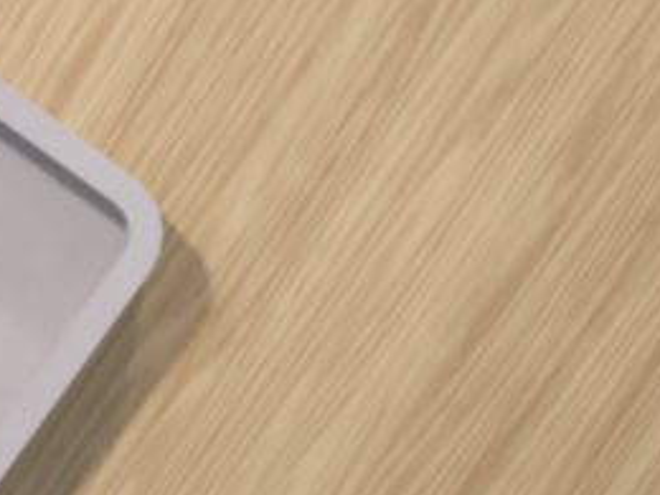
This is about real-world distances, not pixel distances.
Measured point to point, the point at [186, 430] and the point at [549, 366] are 10.1 centimetres apart.
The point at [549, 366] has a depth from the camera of 27.2 centimetres.
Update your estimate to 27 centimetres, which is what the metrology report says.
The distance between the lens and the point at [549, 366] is 27 centimetres.
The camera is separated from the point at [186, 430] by 24.6 centimetres.
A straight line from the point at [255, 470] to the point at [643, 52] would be 14.8 centimetres long.
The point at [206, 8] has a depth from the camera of 23.9 centimetres.
